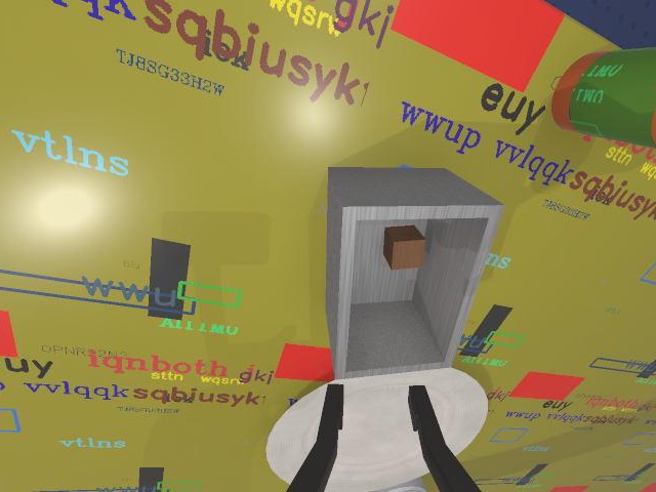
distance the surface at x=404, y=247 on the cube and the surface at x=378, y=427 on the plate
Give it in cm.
Approx. 26.5cm.
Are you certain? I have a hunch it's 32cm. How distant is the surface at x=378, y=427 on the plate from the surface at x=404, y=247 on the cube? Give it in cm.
Approx. 26.5cm.
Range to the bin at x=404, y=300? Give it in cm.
Approx. 25.8cm.
